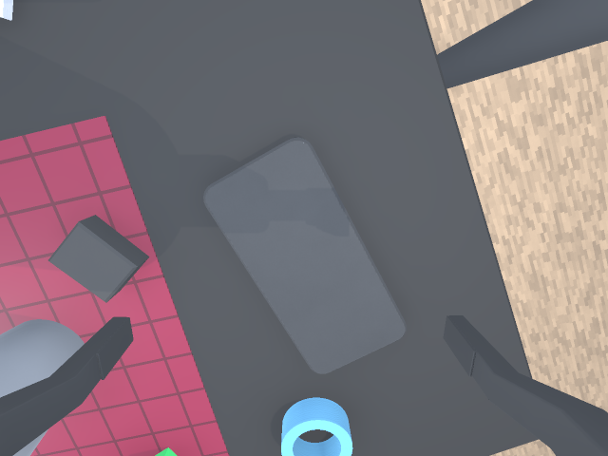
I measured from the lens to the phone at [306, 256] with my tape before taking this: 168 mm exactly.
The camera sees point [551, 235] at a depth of 844 mm.
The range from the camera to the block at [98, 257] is 157 mm.
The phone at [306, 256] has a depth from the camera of 168 mm.
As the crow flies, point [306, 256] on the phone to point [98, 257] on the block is 97 mm.
